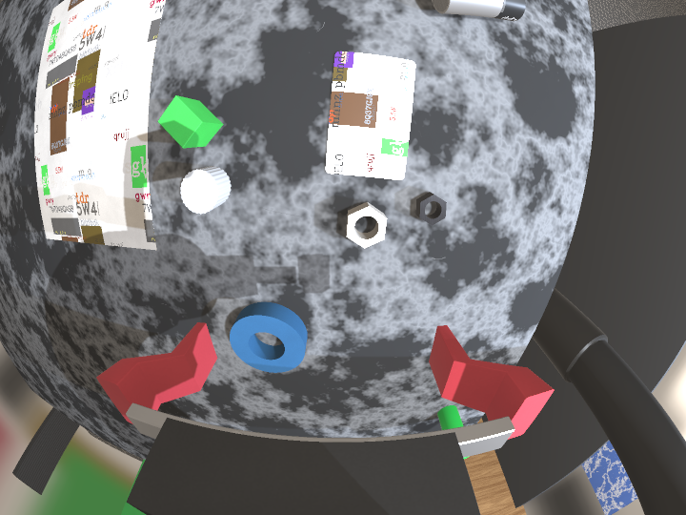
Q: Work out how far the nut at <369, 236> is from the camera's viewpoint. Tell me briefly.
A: Maybe 18.3 cm.
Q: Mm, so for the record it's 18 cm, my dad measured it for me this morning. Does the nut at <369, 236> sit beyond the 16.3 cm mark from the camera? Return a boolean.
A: true
